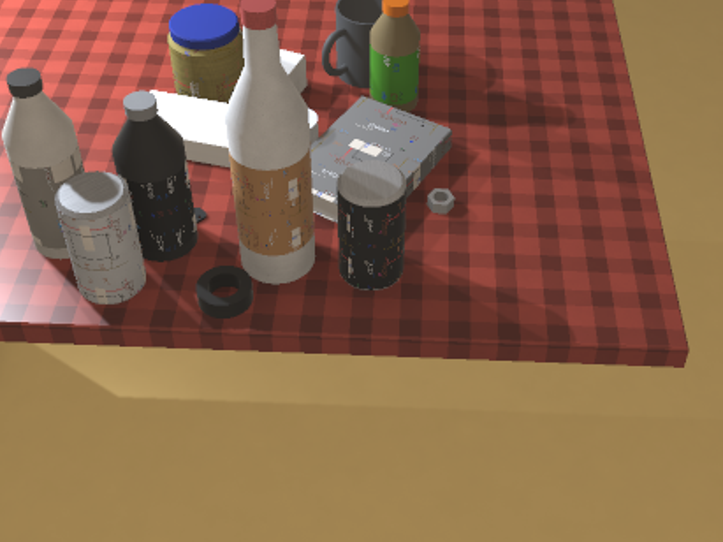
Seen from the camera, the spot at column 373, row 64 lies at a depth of 1215 millimeters.
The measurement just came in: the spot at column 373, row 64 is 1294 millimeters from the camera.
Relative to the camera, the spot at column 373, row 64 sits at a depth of 1294 millimeters.
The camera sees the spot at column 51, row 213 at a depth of 1105 millimeters.
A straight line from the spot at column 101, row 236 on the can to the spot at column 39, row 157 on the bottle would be 105 millimeters long.
